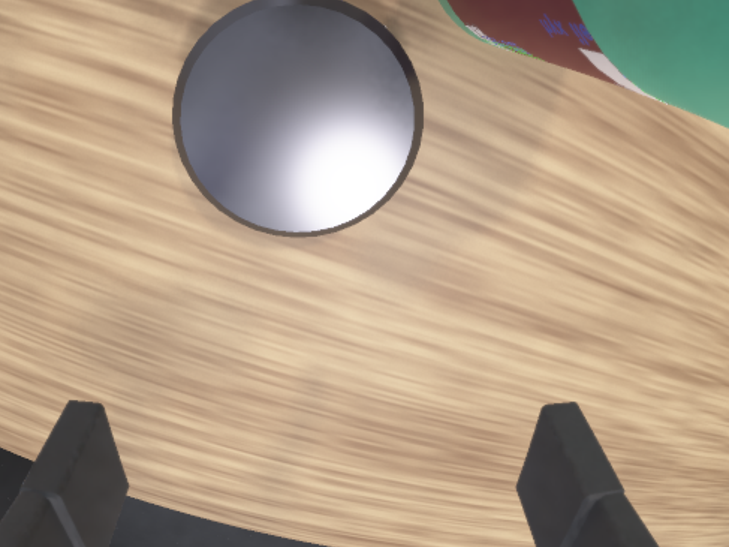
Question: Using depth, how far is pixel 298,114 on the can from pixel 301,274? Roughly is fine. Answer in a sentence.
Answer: My estimate is 9 cm.

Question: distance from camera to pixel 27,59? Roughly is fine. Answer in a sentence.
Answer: It's 18 cm away.

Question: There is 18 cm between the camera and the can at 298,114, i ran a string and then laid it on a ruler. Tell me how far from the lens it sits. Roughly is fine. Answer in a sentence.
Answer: It's 18 cm away.

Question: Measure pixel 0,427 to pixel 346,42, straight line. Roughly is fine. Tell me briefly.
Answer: 33 cm

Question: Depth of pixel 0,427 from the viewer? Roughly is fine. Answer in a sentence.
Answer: The camera is 29 cm from pixel 0,427.

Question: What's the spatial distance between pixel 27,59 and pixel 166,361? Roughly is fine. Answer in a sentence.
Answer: I get 17 cm.

